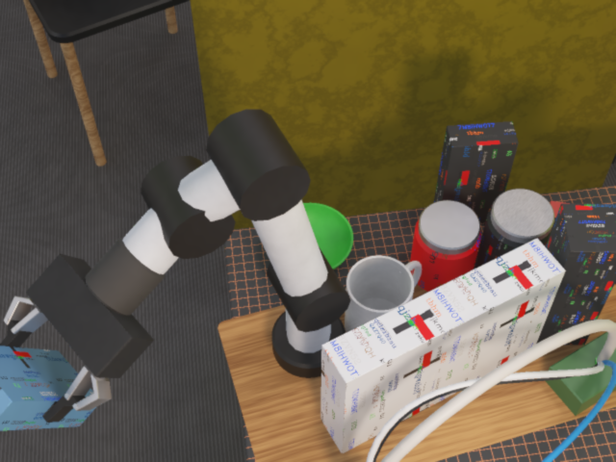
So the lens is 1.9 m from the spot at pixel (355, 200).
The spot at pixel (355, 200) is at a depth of 1.9 m.
